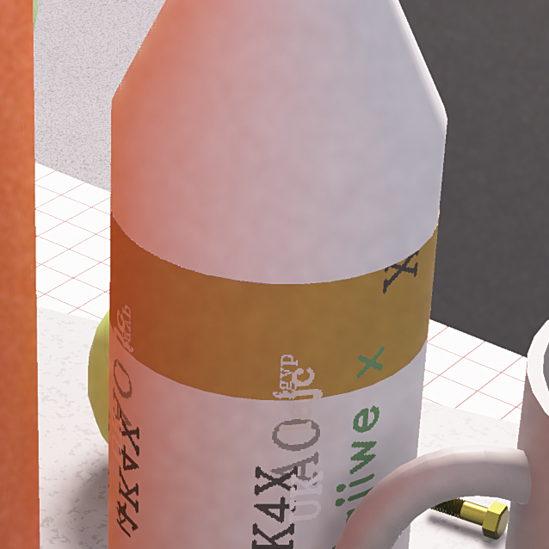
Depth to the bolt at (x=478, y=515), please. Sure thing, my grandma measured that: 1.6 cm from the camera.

About 54.4 cm, going by the photo. Is 1.6 cm a typo?

